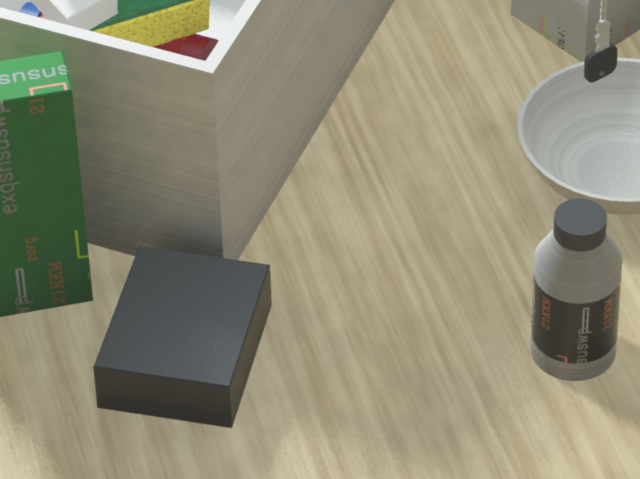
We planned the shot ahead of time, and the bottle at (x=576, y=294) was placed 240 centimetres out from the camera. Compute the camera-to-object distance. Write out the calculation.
Distance ≈ 240.0 cm (given)
No estimate is needed, so the answer is 240.0 cm.
